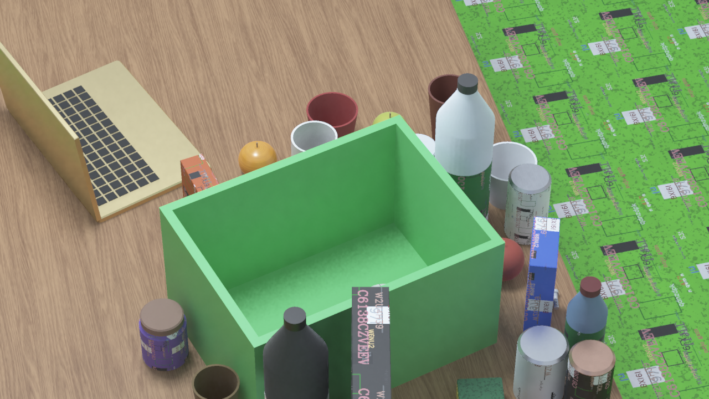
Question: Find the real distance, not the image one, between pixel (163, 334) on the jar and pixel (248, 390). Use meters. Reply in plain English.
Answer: I get 0.17 metres.

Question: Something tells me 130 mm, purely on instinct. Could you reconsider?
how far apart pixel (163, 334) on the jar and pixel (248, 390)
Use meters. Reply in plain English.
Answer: Just about 0.17 metres.

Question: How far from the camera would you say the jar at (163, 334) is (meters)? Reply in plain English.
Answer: 2.97 metres or so.

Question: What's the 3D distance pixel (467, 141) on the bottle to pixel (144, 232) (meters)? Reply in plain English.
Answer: Around 0.55 metres.

